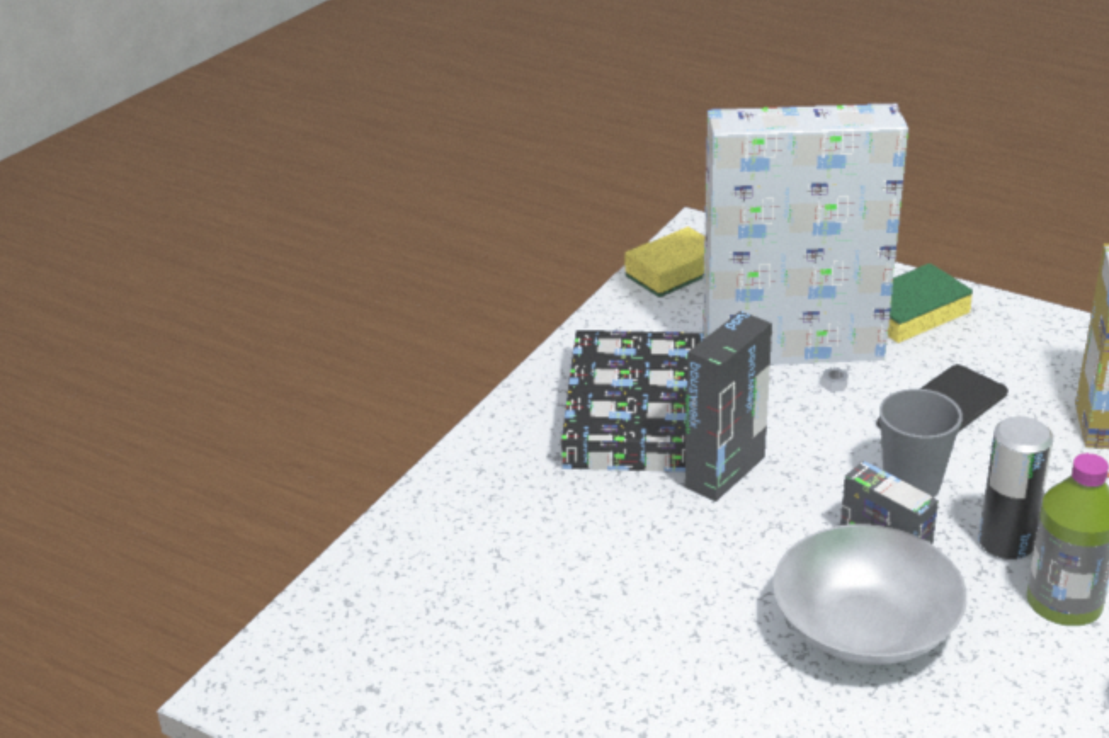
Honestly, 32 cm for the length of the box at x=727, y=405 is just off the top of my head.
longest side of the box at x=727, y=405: 18 cm
